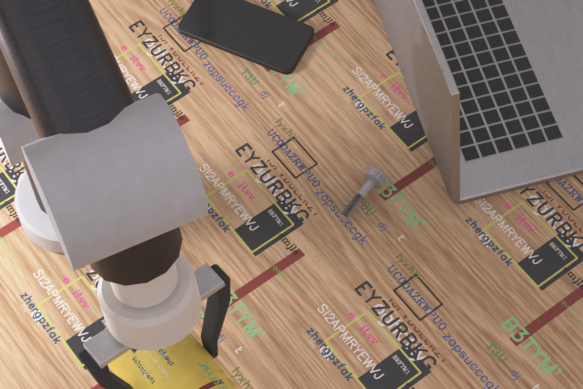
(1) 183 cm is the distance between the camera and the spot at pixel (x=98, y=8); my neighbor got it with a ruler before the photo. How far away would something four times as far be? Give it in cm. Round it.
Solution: 732 cm
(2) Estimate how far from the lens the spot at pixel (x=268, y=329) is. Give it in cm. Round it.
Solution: 159 cm
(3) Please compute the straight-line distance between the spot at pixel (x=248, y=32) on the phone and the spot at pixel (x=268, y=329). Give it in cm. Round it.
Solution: 42 cm
